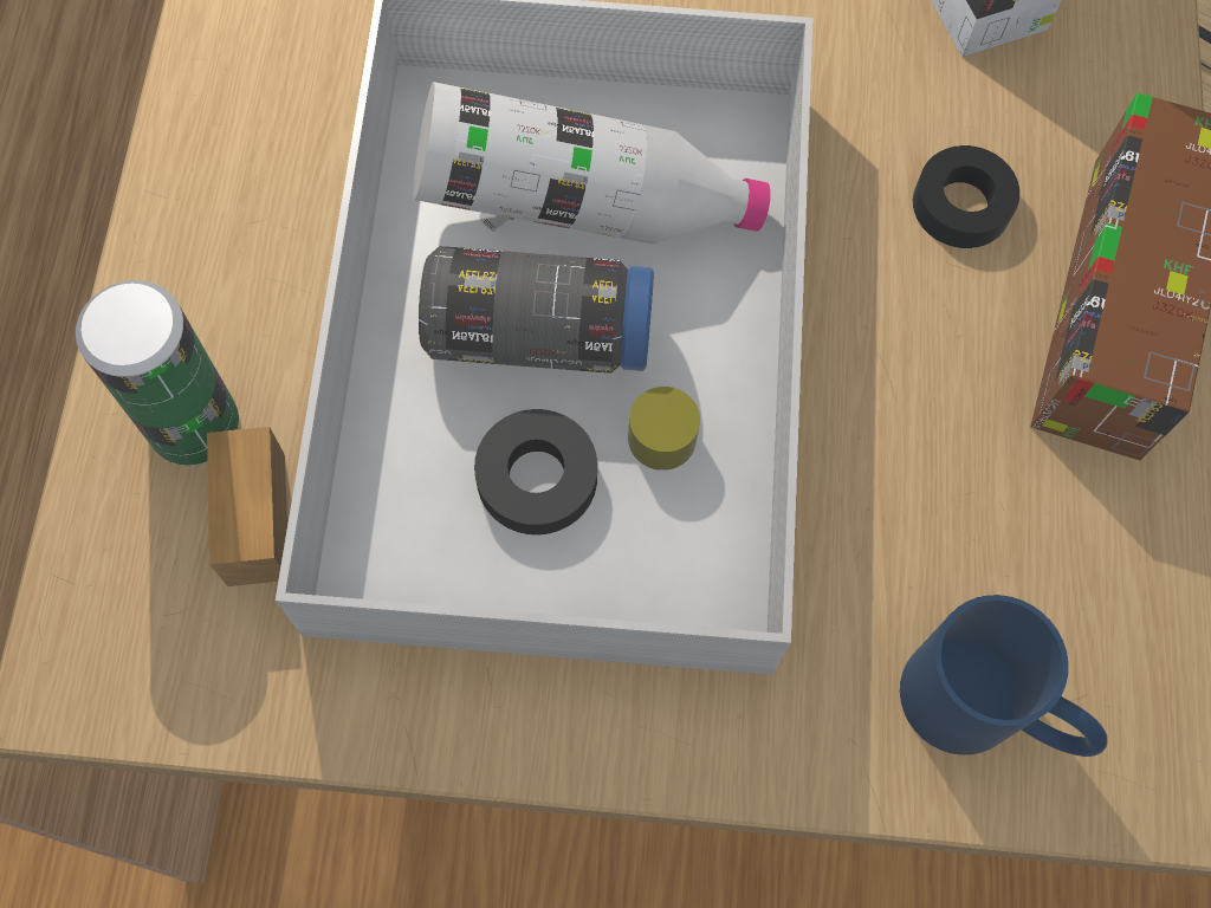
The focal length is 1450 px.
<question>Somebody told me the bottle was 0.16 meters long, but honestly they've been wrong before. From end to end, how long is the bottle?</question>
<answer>0.21 meters</answer>
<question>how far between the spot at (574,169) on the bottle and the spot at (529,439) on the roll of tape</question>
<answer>0.154 meters</answer>
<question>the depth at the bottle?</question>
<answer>0.819 meters</answer>
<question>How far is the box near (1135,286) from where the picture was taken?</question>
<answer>0.801 meters</answer>
